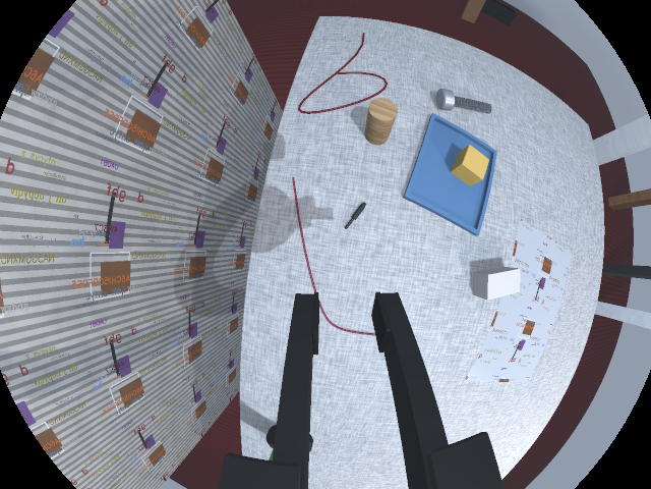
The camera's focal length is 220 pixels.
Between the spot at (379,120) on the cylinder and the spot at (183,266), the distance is 493 millimeters.
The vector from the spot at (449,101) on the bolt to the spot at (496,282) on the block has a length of 283 millimeters.
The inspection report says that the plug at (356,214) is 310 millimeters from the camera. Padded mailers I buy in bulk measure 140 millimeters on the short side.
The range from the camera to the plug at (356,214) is 310 millimeters.
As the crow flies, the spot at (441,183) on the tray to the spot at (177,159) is 525 millimeters.
